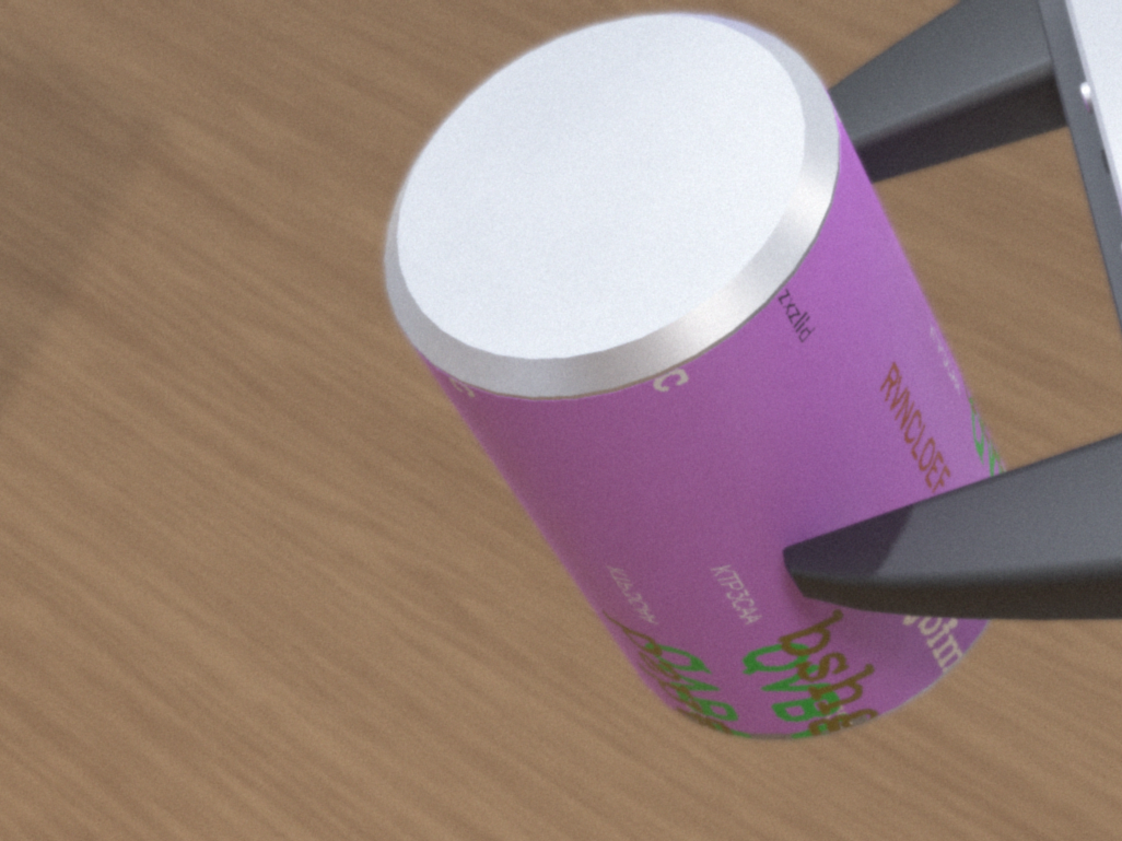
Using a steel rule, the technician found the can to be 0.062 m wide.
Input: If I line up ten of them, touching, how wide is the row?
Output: Going by the figure you gave, it's 0.62 m.
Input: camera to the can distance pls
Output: That's 0.409 m.
